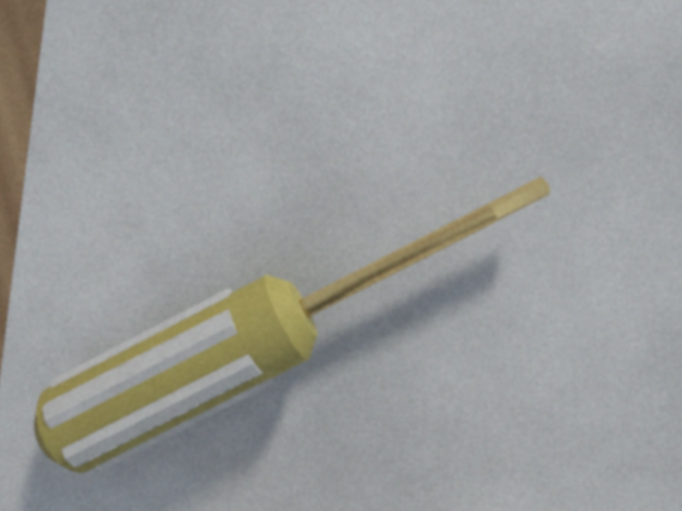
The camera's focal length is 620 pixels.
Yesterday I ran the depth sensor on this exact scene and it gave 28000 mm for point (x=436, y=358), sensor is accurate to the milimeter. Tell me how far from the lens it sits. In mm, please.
Roughly 118 mm. The 28000 mm figure must have the wrong number or unit.
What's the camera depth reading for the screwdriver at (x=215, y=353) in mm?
99 mm.
